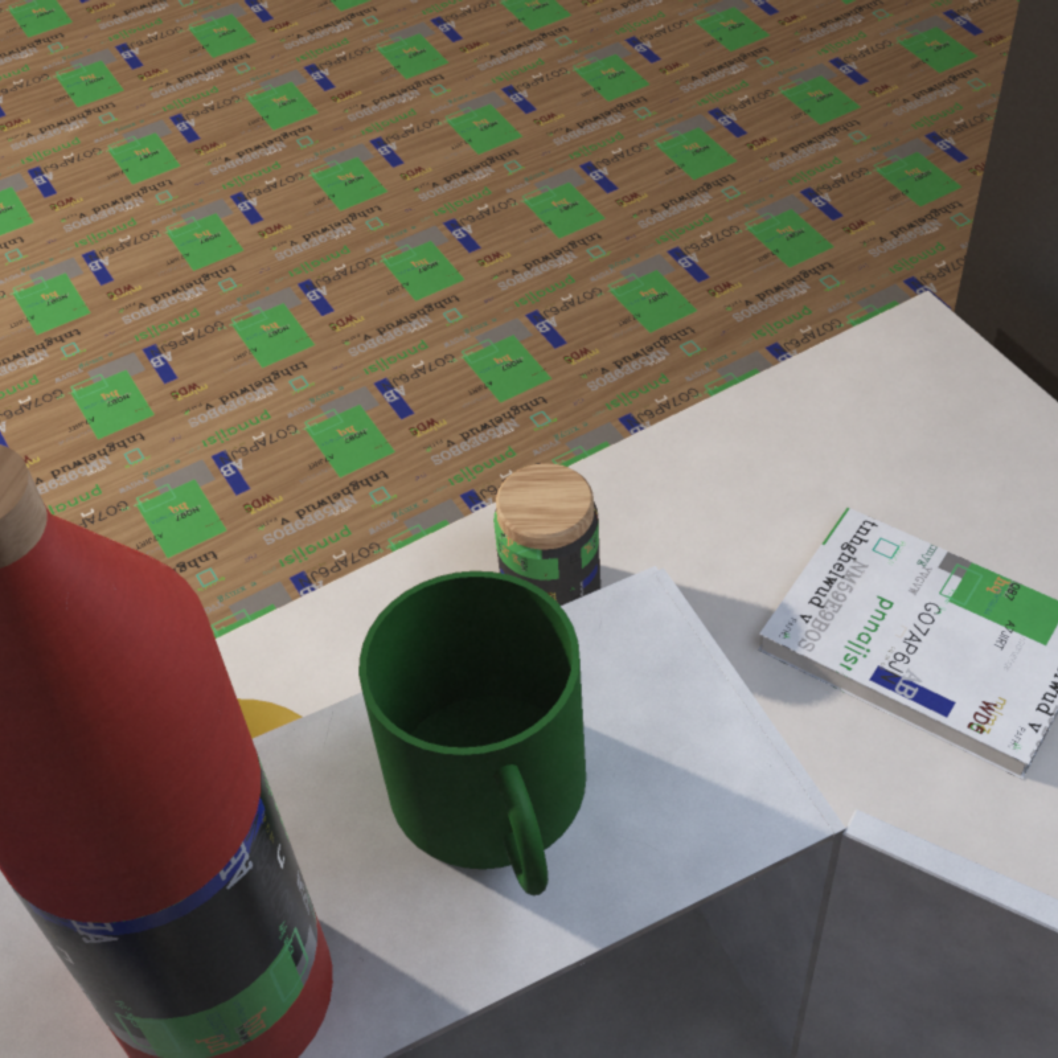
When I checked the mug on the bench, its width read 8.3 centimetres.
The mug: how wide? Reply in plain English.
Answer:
I'll go with the given 8.3 centimetres.
